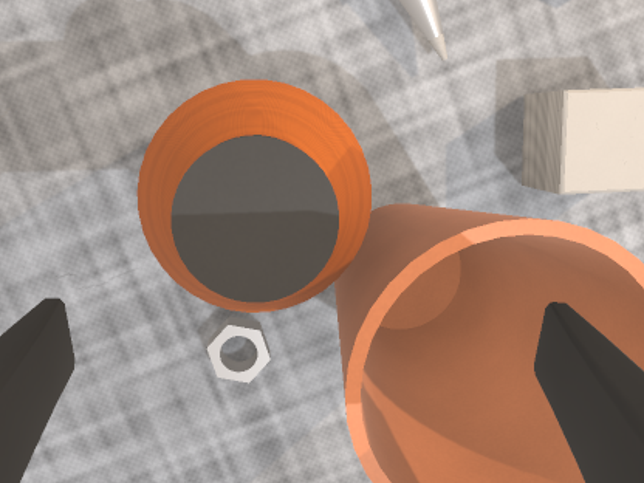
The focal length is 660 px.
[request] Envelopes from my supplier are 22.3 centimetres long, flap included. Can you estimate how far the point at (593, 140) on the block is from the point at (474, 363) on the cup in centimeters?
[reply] 7.6
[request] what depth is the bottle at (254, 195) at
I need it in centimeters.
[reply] 11.6
